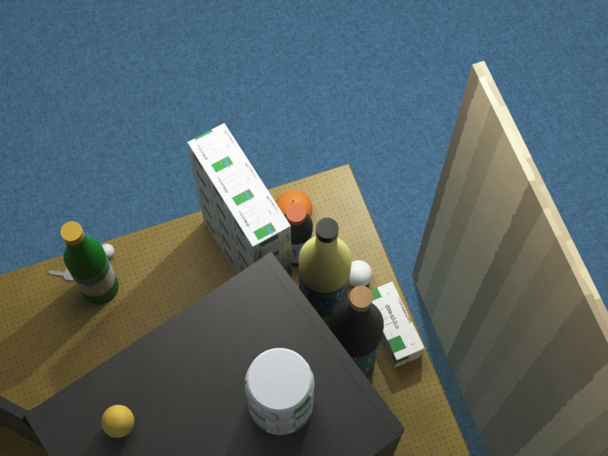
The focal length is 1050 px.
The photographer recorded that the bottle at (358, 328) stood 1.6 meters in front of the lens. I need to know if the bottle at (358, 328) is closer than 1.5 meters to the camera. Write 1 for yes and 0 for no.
0
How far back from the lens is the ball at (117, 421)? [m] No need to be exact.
1.4 meters
